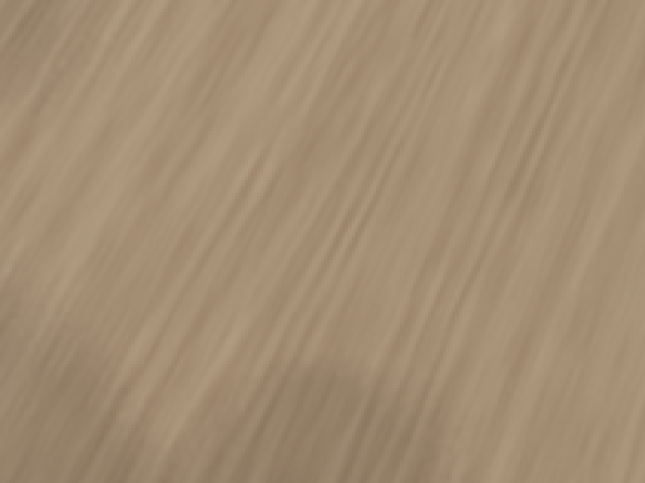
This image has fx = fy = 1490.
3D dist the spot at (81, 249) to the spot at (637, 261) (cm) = 8
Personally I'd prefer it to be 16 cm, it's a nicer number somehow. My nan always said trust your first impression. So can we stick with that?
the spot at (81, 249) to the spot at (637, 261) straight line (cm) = 8
